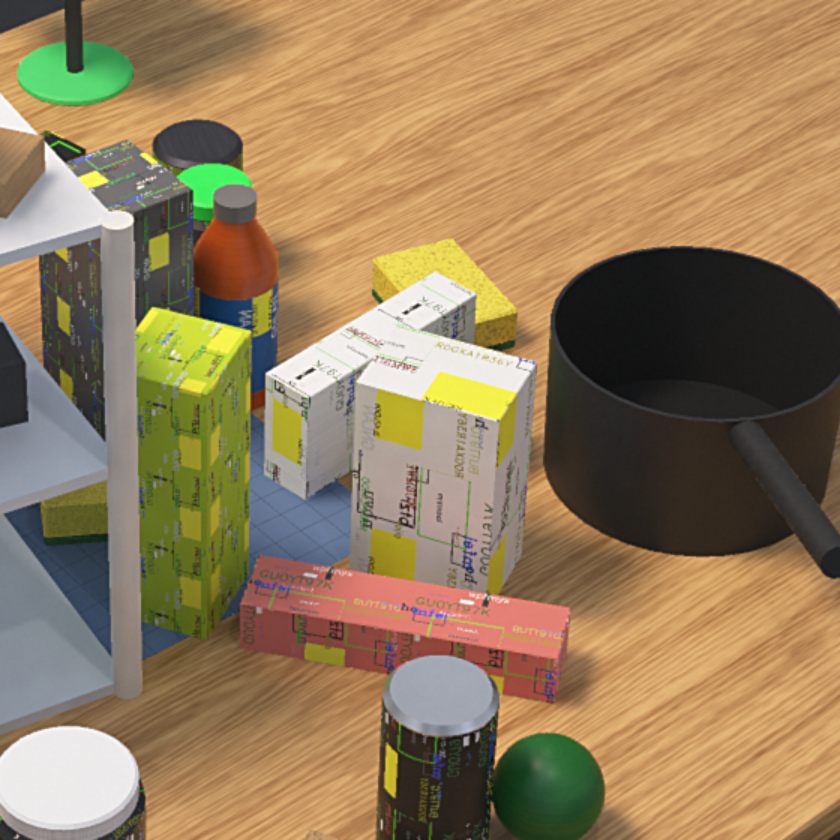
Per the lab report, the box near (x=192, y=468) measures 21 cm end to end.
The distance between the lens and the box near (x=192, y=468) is 176 cm.
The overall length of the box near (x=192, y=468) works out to 21 cm.
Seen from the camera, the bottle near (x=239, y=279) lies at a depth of 197 cm.
